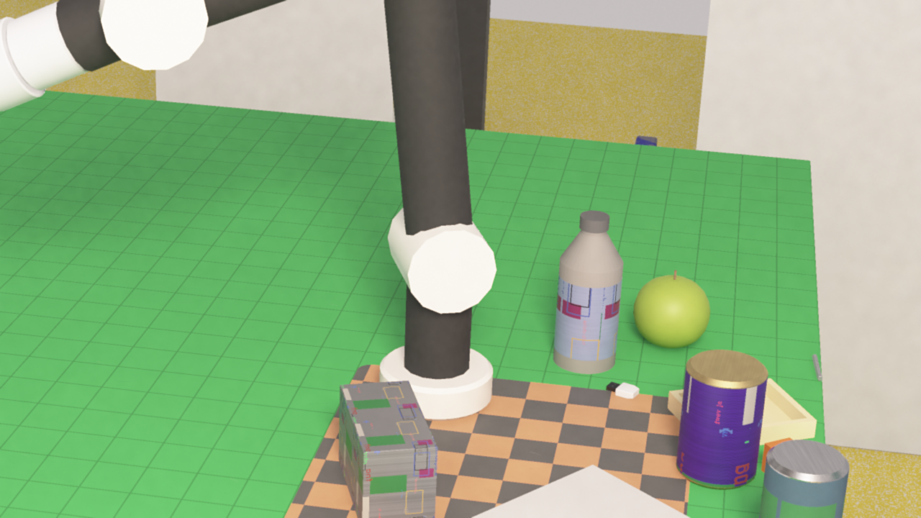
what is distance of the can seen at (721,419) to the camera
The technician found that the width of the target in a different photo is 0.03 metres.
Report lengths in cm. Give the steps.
True span: about 7.2 cm
Opposite edges: (681, 415), (761, 424)
Span in the image = sqrt((761 - 681)^2 + (424 - 415)^2) = 81 px
Focal length: about 1780 px
Depth = focal length * true span / span in the image = 1780 * 7.2 / 81 = 158.2 cm
